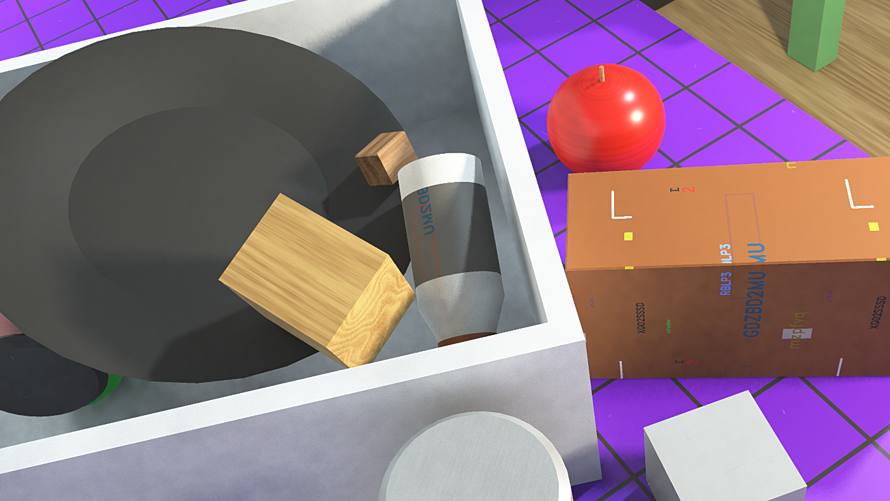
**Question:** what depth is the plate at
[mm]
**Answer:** 506 mm

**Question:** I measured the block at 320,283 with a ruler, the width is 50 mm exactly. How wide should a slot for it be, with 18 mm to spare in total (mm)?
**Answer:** 68 mm

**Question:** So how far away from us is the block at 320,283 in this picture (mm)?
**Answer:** 404 mm

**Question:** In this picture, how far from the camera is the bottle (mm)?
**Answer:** 461 mm

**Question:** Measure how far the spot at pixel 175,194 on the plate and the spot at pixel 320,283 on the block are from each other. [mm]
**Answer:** 145 mm

